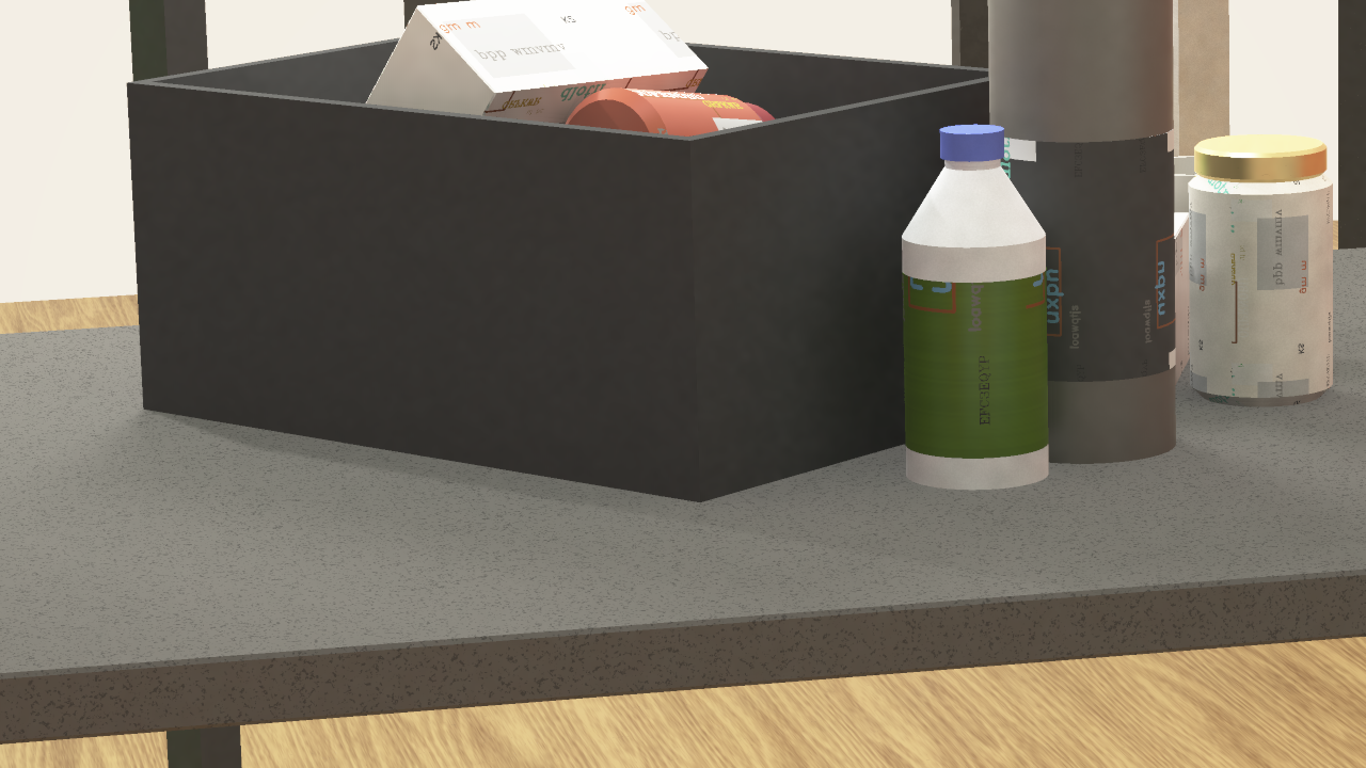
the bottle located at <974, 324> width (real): 7 cm
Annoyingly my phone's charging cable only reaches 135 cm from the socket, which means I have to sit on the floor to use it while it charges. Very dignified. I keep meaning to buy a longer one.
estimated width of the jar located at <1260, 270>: 7 cm
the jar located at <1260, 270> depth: 237 cm
